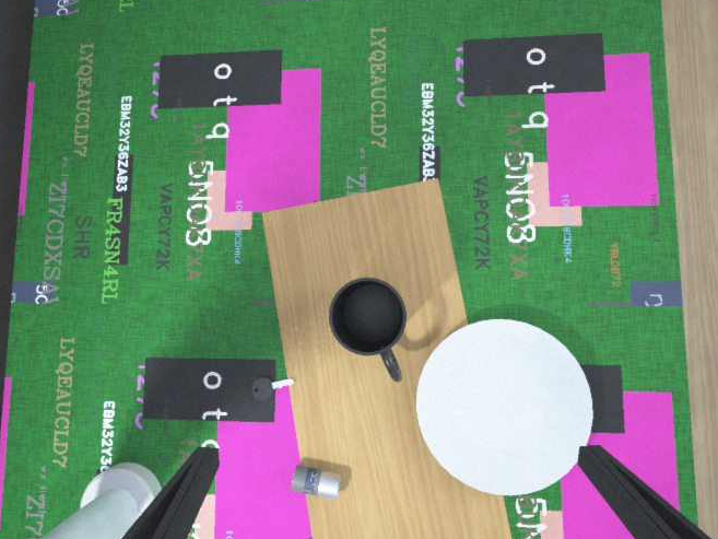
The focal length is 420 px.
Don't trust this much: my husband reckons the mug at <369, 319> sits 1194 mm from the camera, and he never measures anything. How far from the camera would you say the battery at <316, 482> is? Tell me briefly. The battery at <316, 482> sits 454 mm from the camera.
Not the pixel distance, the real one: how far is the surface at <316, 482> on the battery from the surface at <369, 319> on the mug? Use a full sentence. In the real scene, the surface at <316, 482> on the battery and the surface at <369, 319> on the mug are separated by 182 mm, point to point.
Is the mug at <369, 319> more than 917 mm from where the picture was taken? No.
